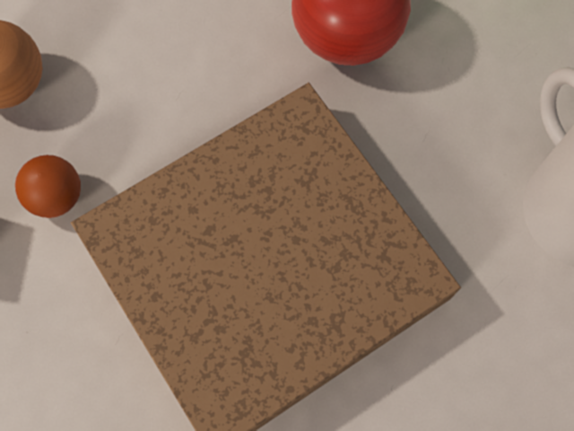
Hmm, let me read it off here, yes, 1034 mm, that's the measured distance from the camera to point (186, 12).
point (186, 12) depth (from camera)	1034 mm.
